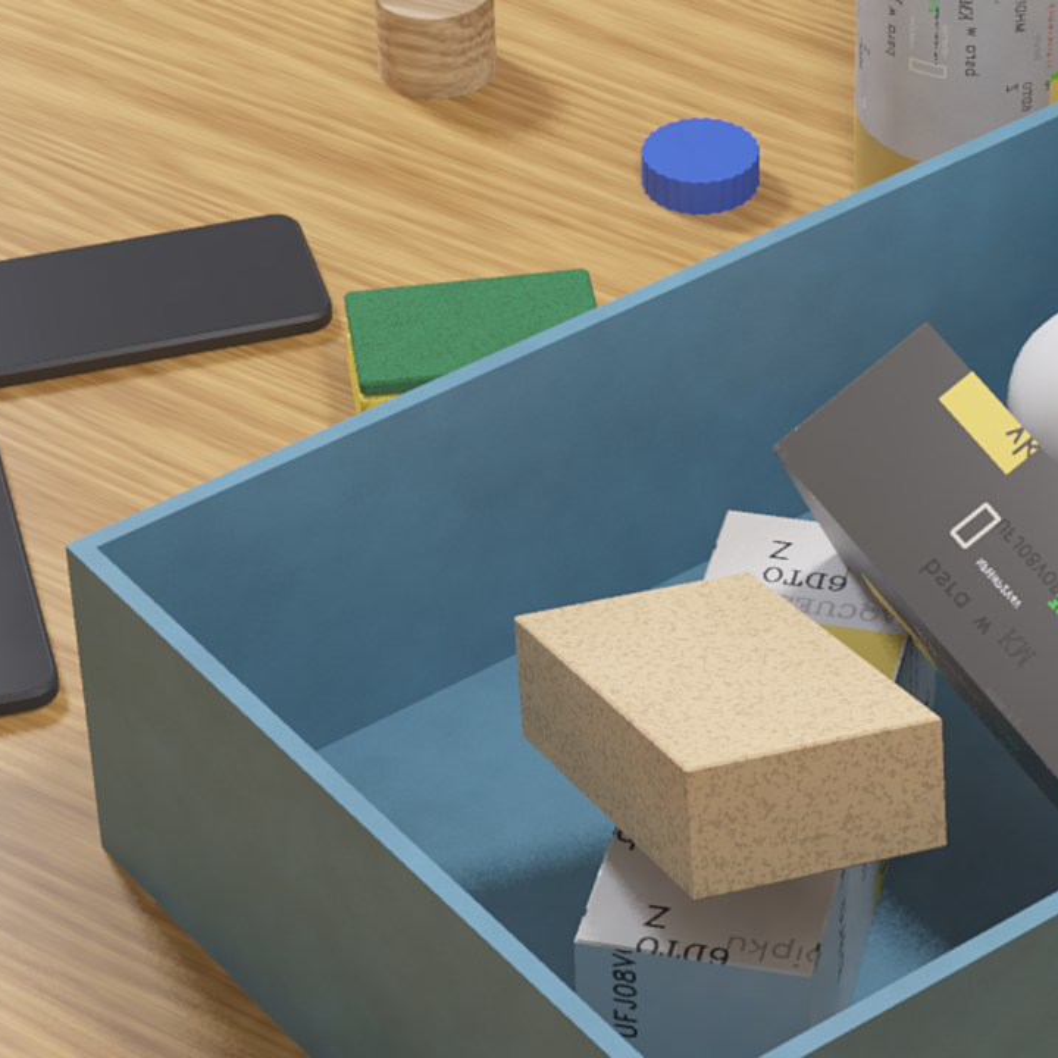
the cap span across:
0.04 metres
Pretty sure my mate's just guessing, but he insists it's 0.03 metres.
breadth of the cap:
0.04 metres
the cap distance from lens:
1.67 metres
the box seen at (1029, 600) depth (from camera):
1.29 metres
